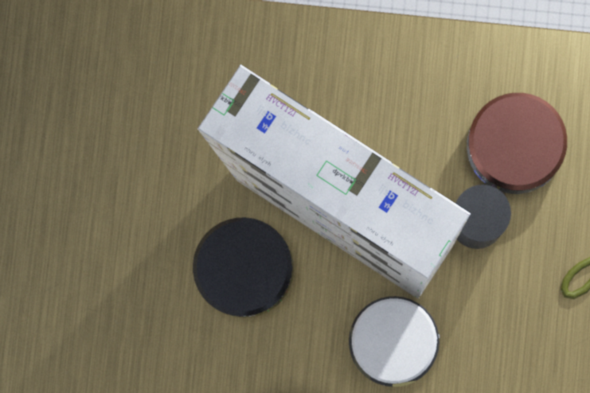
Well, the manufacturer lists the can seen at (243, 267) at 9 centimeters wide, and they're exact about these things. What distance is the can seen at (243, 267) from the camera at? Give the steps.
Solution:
Physical span = 9.0 cm (your figure)
Edges: (193, 267), (293, 267)
Span in the image = 293 - 193 = 100 px
Focal length ~ 1490 px
Depth = focal length * physical span / span in the image = 1490 * 9.0 / 100 = 134.1 cm
